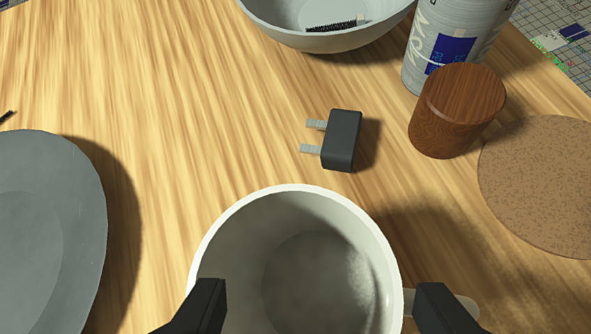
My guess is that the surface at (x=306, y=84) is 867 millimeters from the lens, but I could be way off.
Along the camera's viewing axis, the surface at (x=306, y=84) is 255 millimeters out.
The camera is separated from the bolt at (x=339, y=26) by 256 millimeters.
